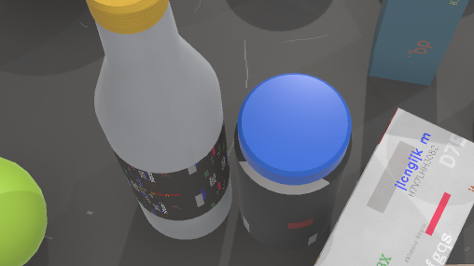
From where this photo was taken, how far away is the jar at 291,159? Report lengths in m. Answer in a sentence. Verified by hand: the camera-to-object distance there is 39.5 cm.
The depth is 0.395m.
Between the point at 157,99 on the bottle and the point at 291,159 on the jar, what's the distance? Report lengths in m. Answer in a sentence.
I get 0.084m.
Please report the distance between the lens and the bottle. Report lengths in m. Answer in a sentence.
That's 0.353m.
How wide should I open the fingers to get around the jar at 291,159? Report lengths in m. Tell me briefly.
0.066m
